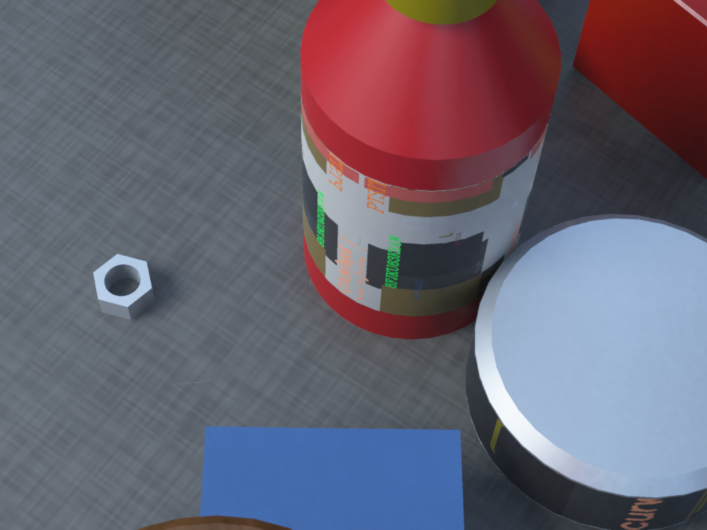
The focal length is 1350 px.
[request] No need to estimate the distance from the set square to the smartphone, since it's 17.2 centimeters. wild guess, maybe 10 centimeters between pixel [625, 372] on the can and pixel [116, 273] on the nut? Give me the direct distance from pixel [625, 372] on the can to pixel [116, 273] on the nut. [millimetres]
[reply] About 153 mm.
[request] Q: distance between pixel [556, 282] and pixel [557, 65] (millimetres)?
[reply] About 67 mm.
